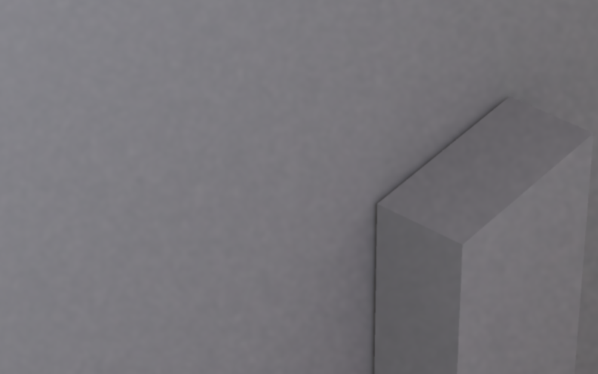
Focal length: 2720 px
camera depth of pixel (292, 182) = 62cm.
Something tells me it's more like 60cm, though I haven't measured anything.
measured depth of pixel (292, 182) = 62cm.
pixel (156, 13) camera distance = 55cm.
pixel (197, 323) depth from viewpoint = 61cm.
